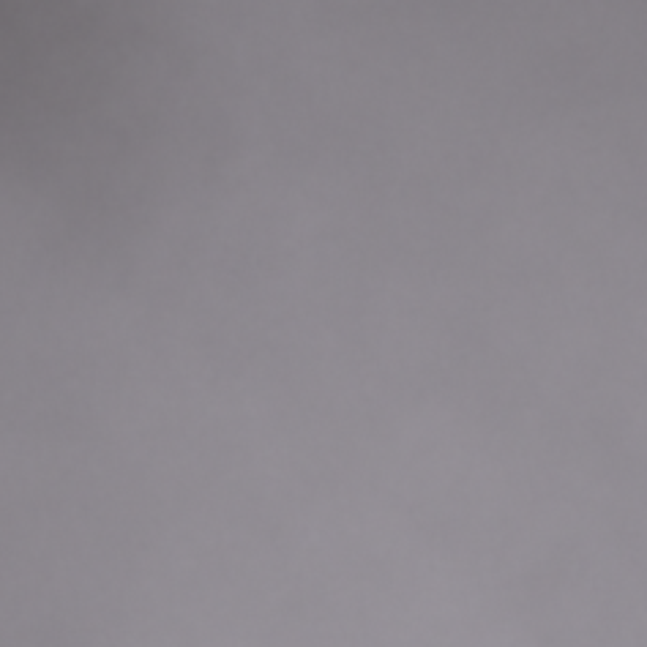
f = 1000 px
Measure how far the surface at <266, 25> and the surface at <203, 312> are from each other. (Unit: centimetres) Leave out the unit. 5.6
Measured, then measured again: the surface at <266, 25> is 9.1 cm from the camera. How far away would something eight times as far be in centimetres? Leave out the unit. 72.8
